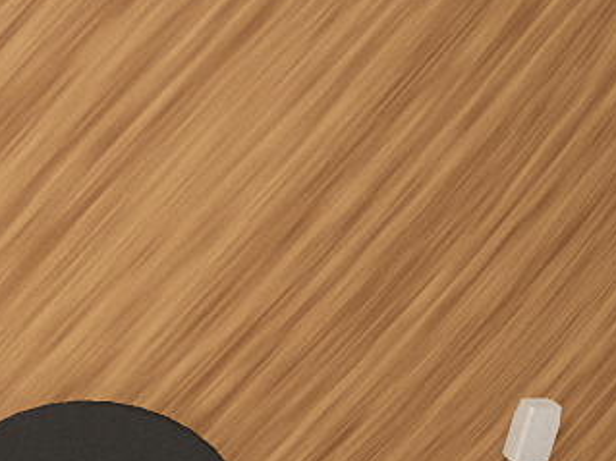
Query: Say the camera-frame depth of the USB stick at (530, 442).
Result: About 0.218 meters from the camera.
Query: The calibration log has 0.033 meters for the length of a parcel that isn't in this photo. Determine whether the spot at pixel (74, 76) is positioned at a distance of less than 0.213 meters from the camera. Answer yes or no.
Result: yes
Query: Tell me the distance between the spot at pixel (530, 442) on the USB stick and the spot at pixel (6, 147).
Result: Close to 0.185 meters.
